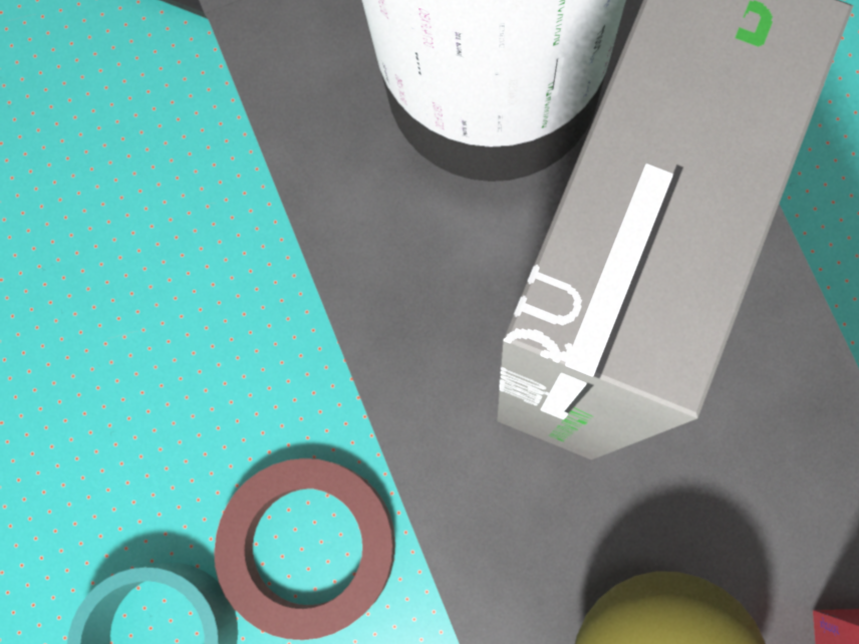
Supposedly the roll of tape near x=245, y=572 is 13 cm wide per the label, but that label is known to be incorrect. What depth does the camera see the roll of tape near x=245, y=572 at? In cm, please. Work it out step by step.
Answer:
Physical size ≈ 11.5 cm
Edge pixels: (239, 613), (369, 483)
Size in pixels = √((369 − 239)² + (613 − 483)²) = 184 px
Focal length ≈ 970 px
Distance from the camera = focal length × physical size ÷ size in pixels = 970 × 11.5 ÷ 184 = 60.6 cm
